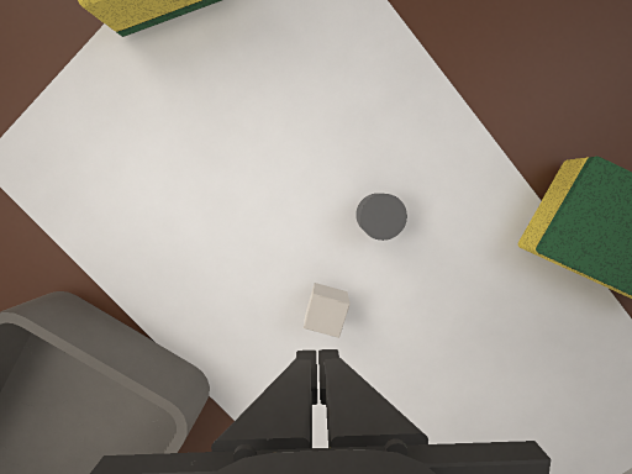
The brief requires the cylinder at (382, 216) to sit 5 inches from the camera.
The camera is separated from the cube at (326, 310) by 8 inches.
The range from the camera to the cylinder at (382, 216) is 8 inches.
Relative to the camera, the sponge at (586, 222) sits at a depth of 8 inches.
